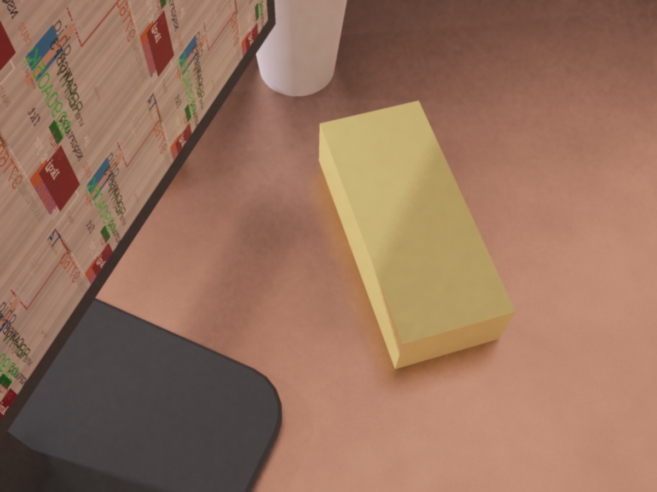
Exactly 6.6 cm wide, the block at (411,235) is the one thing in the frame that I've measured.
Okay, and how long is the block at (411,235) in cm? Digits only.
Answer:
14.1
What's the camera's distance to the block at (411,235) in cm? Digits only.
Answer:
39
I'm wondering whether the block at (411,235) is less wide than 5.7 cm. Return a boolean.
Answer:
false
